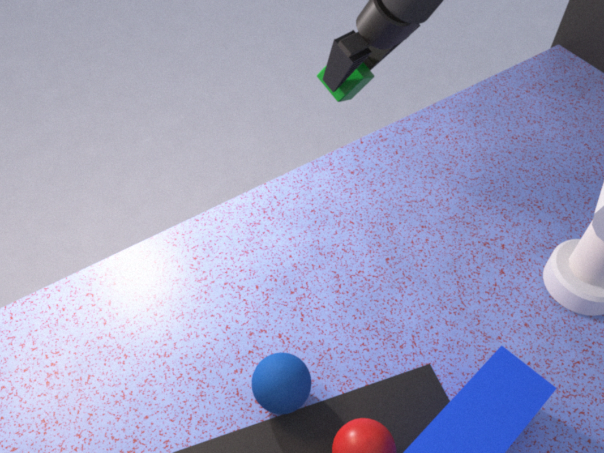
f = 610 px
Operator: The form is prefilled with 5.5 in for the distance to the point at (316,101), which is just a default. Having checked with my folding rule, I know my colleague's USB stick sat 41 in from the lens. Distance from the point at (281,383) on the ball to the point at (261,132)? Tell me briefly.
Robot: It's about 49.5 in.
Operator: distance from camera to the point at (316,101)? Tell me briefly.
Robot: Its depth is about 71.9 in.
